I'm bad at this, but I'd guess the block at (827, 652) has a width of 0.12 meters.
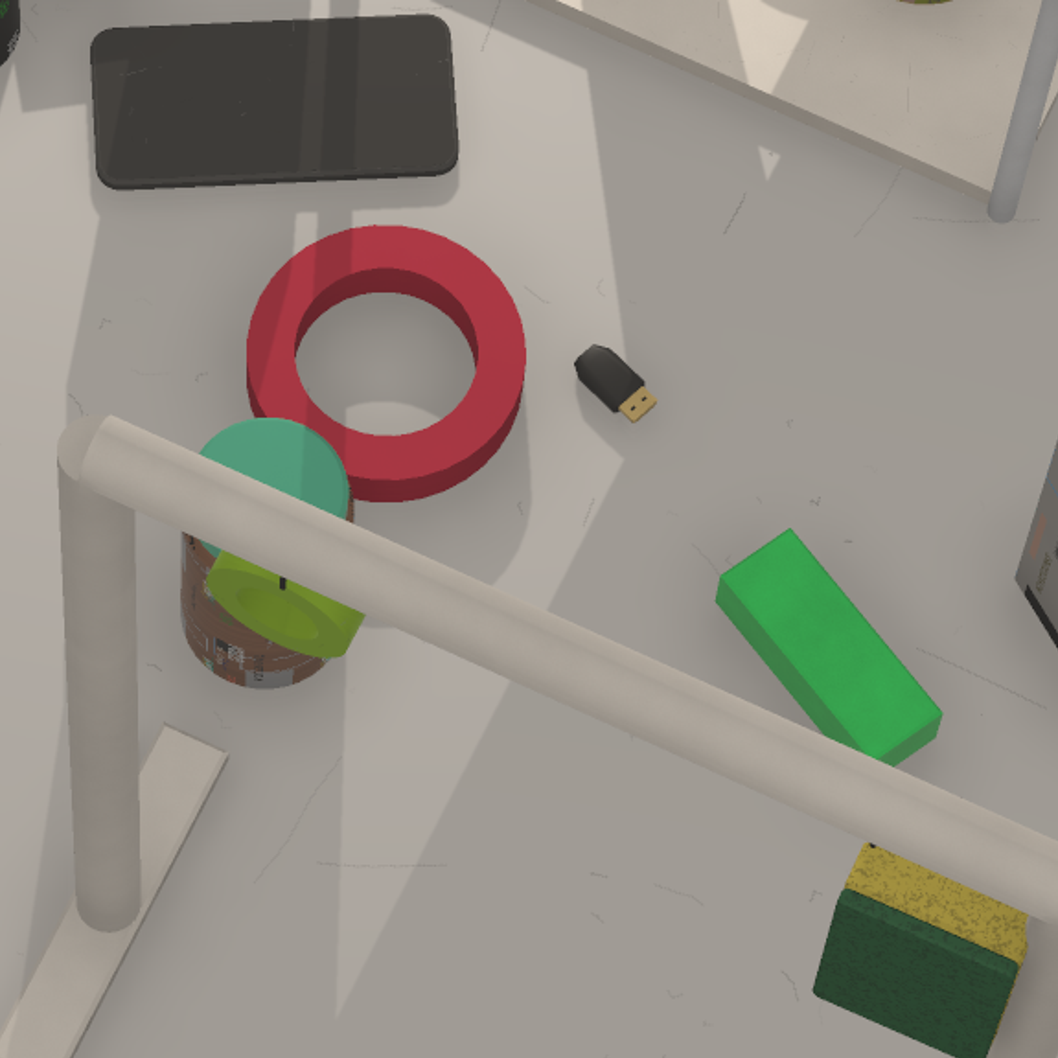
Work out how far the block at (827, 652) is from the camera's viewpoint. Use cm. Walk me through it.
True span ≈ 4.2 cm
Edge pixels: (788, 689), (868, 623)
Apparent span = √((868 − 788)² + (689 − 623)²) = 104 px
Focal length ≈ 6630 px
Depth = focal length × true span / apparent span = 6630 × 4.2 / 104 = 267.8 cm
